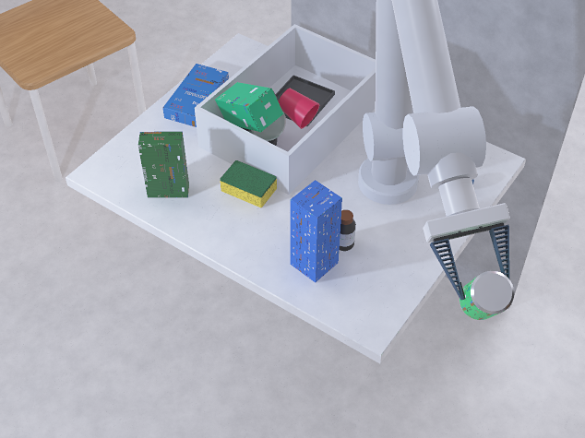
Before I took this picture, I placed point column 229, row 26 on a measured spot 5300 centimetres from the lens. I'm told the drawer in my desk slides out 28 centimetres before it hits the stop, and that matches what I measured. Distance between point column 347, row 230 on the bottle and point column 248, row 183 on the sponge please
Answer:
Straight line: 26 centimetres.
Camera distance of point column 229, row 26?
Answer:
It looks closer to 382 centimetres, so I'd double-check that 5300 centimetres.
